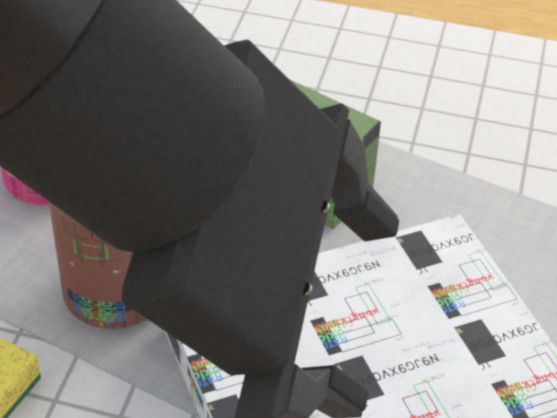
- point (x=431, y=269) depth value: 91 centimeters
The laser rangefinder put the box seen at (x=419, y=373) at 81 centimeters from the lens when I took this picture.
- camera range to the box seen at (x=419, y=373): 81 centimeters
